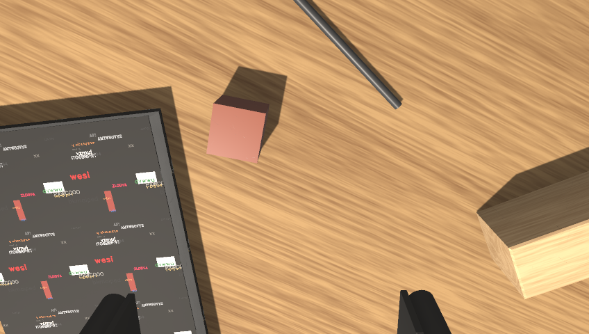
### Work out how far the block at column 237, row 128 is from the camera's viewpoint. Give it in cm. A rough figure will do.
roughly 27 cm

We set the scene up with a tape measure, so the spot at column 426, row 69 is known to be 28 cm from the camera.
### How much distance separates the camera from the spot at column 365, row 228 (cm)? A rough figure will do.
roughly 32 cm

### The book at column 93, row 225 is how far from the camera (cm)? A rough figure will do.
roughly 29 cm

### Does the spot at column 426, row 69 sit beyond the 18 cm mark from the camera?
yes

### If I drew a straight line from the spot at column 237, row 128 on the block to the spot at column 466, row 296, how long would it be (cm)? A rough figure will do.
roughly 22 cm

